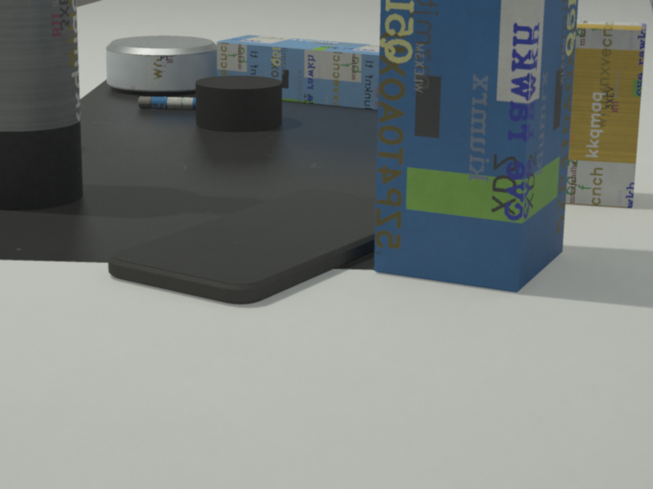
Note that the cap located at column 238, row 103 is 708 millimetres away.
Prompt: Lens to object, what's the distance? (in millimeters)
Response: 708

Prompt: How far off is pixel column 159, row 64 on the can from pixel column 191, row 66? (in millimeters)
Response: 19

